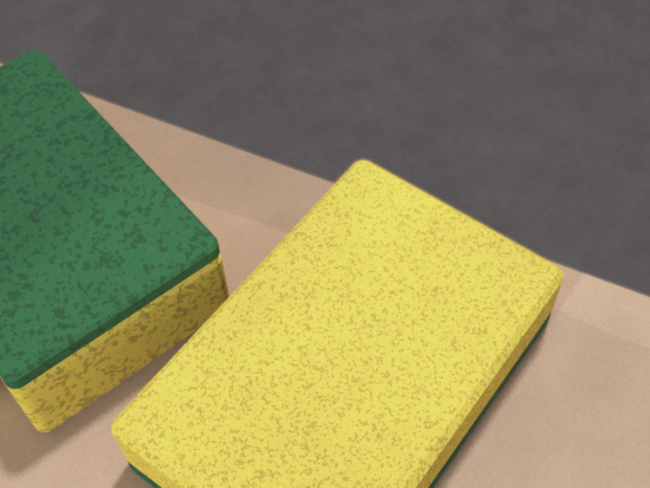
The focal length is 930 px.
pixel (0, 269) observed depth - 24.6 cm.
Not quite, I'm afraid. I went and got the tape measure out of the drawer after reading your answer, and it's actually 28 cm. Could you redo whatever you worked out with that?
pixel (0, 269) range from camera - 28 cm.
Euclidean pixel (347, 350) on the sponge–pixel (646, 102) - 148.4 cm.
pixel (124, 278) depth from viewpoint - 27.7 cm.
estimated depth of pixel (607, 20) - 173.8 cm.
